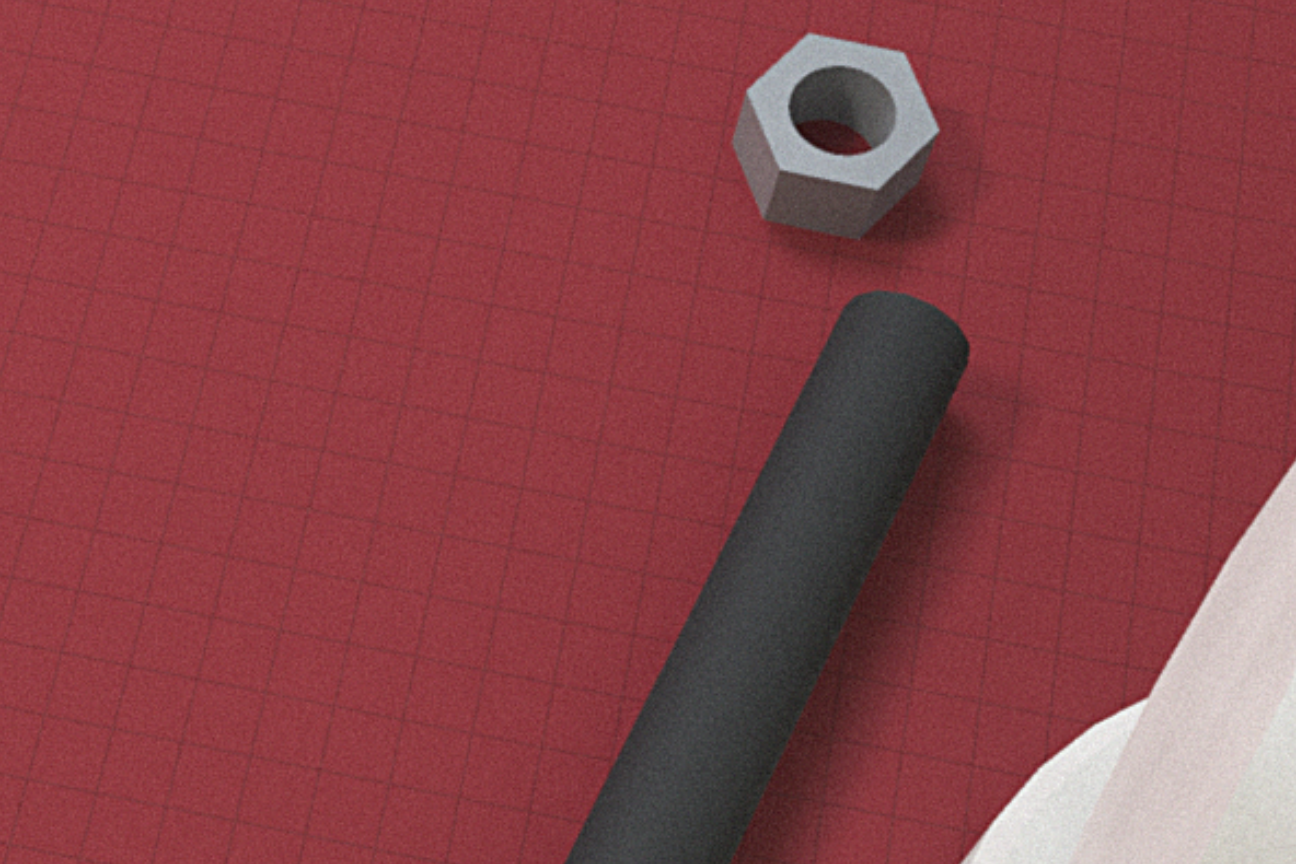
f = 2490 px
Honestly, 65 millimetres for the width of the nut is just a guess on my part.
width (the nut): 36 millimetres
